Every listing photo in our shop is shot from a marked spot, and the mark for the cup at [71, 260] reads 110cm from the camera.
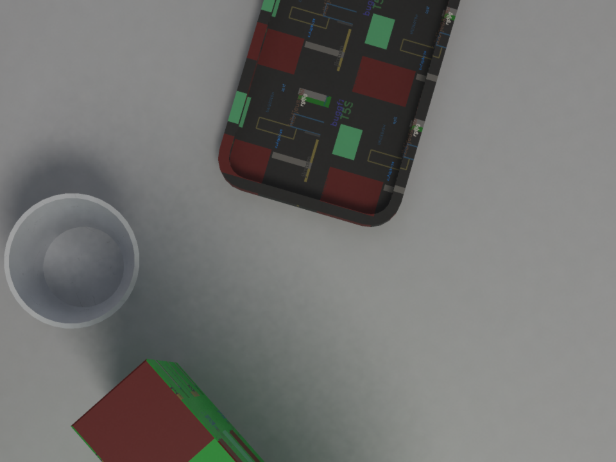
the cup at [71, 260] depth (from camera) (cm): 110
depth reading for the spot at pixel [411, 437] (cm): 110
